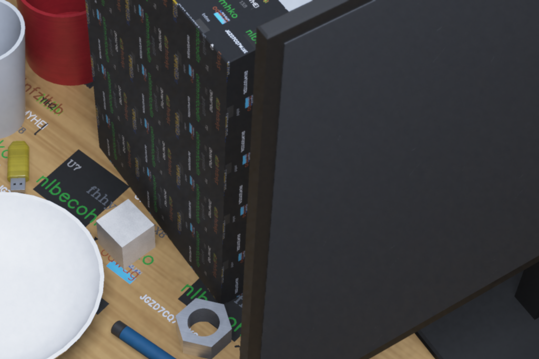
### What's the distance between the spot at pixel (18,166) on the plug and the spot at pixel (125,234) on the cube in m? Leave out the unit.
0.125

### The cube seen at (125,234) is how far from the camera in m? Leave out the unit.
1.117

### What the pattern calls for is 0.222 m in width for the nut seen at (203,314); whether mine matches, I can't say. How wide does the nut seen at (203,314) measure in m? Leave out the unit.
0.041

